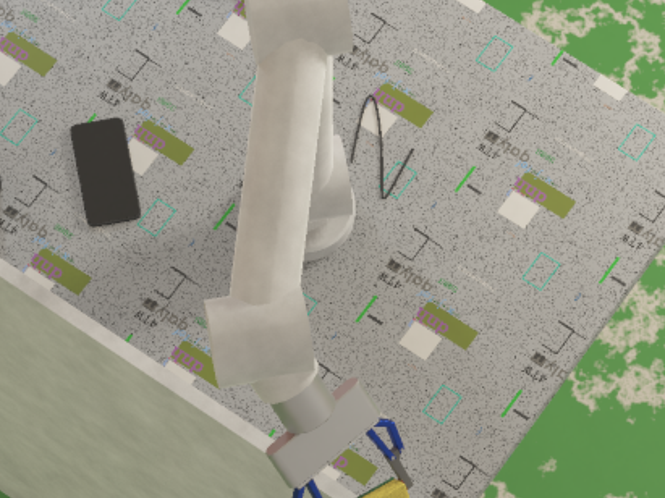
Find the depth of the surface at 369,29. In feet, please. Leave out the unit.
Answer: 15.4
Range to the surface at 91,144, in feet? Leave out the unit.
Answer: 15.2
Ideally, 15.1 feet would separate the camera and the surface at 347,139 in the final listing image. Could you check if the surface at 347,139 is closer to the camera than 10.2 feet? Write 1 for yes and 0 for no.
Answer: 0
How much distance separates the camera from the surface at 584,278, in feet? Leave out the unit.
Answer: 14.9
